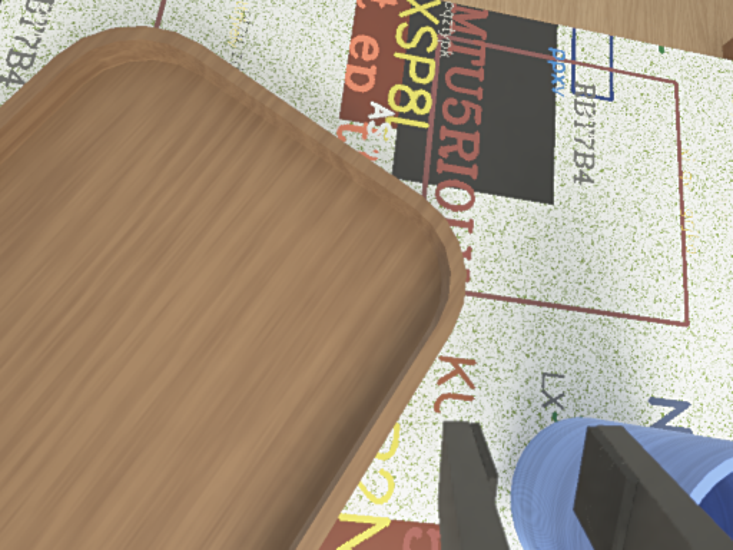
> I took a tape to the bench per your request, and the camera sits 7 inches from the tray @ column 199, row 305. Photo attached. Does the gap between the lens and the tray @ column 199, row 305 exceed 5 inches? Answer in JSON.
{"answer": true}
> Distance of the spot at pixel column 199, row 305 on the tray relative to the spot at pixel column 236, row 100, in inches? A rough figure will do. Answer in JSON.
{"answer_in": 4}
